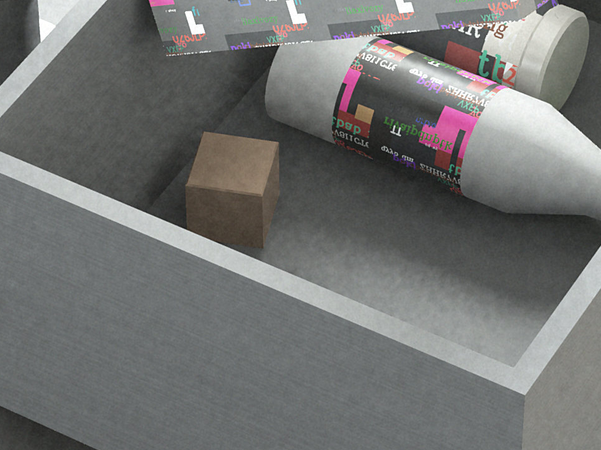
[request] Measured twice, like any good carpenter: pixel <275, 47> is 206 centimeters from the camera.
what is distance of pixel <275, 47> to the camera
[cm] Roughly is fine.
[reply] It's 206 centimeters away.
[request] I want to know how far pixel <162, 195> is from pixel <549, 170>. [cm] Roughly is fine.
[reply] It comes to 22 centimeters.
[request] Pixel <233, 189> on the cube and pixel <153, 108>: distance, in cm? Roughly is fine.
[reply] 6 centimeters
